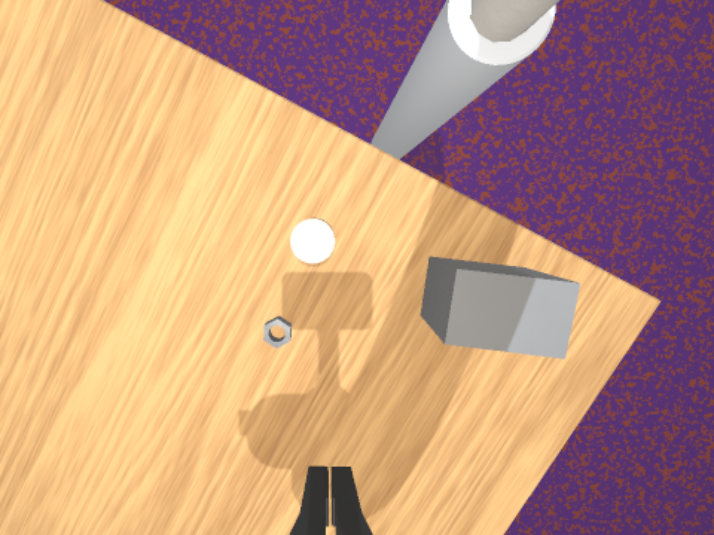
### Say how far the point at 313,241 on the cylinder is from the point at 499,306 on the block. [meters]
0.158

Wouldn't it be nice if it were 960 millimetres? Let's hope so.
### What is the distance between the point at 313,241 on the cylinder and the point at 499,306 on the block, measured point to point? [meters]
0.158

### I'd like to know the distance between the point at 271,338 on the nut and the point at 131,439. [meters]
0.191

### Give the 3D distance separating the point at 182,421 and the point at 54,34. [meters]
0.397

